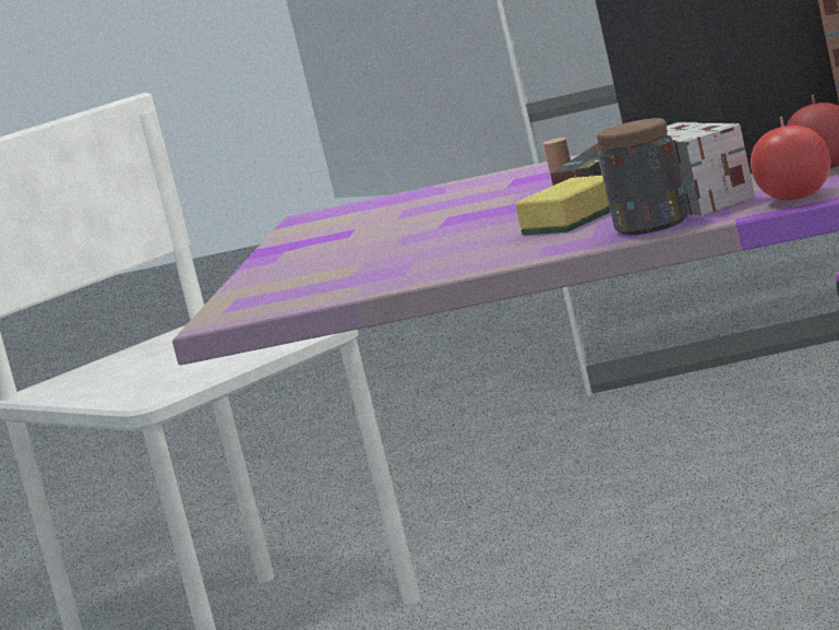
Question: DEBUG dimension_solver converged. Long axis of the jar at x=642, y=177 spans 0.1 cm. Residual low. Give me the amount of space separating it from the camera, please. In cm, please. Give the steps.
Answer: 0.1 cm can't be right, so I'll go by the picture.
Real size ≈ 11.2 cm
Edge pixels: (629, 122), (653, 232)
Apparent size = √((653 − 629)² + (232 − 122)²) = 113 px
Focal length ≈ 2280 px
Distance from the camera = focal length × real size / apparent size = 2280 × 11.2 / 113 = 226.0 cm
